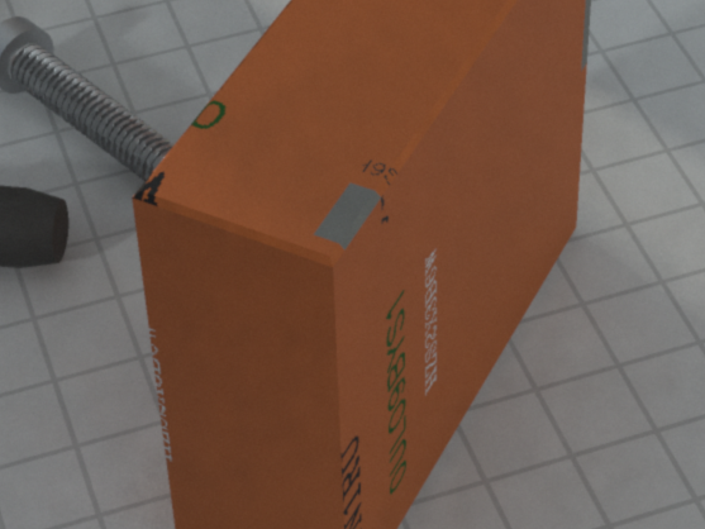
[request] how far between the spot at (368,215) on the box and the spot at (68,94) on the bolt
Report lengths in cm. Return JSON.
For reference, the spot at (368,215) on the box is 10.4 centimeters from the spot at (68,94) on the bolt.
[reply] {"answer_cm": 10.4}
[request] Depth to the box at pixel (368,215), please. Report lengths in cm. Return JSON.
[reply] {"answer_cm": 23}
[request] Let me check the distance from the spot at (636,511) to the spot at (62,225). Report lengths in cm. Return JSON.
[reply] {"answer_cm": 8.9}
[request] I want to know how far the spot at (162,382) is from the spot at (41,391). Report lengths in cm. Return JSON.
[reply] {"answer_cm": 4.5}
